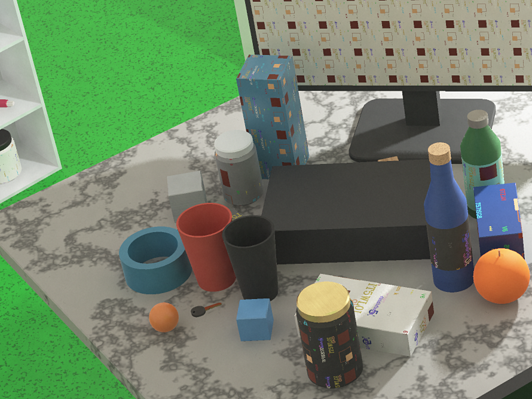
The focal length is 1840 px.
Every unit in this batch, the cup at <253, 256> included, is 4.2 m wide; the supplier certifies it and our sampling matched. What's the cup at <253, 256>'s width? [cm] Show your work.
4.2 m can't be right, so I'll go by the picture.
Distance ~ 262.7 cm
Edges: (230, 260), (275, 257)
Size in the image = sqrt((275 - 230)**2 + (260 - 257)**2) = 45 px
Real size = distance * size in the image / focal length = 262.7 * 45 / 1840 = 6.4 cm
